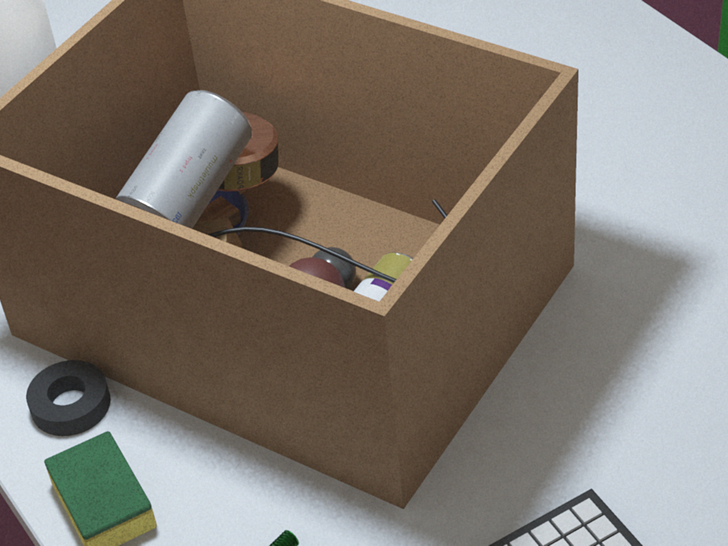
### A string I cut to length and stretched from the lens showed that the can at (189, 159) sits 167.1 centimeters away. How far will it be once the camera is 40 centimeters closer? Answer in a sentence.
It works out to 127.1 centimeters.

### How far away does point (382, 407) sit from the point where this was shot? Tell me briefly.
147.7 centimeters from the camera.

